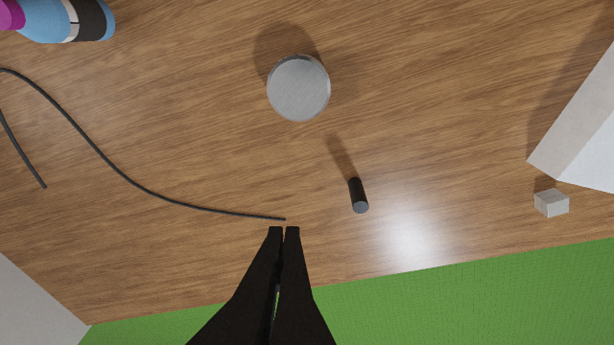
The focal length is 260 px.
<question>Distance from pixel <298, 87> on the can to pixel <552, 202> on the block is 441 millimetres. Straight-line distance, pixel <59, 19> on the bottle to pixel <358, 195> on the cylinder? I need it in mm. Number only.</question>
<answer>401</answer>
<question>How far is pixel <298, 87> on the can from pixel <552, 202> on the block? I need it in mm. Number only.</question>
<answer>441</answer>
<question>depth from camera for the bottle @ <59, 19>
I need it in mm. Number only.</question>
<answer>264</answer>
